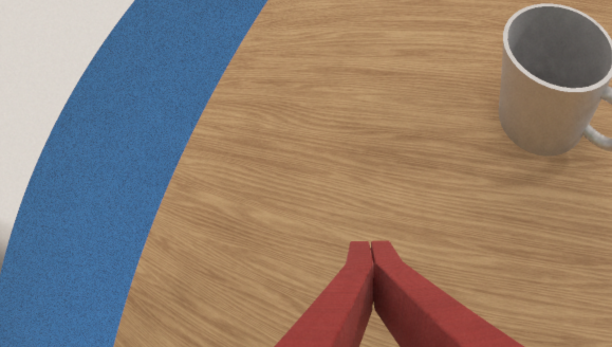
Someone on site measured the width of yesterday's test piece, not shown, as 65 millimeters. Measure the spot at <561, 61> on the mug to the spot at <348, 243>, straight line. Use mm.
233 millimeters
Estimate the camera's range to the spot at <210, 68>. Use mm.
2016 millimeters
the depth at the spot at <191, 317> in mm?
296 millimeters
